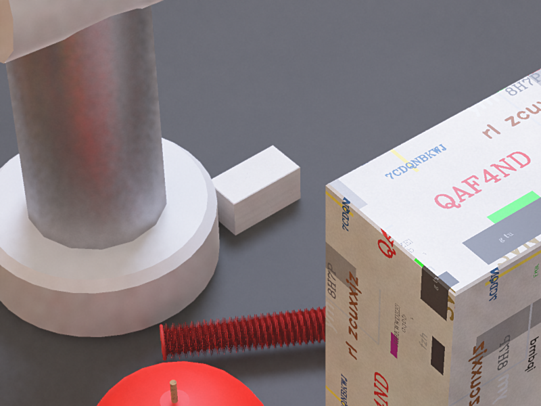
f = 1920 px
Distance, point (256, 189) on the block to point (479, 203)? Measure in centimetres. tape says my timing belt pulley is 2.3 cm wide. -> Roughly 29.8 cm
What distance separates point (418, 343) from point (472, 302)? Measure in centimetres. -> Roughly 3 cm
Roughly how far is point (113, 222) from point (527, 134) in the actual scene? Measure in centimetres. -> Roughly 26 cm
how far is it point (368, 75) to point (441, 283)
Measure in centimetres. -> Roughly 41 cm
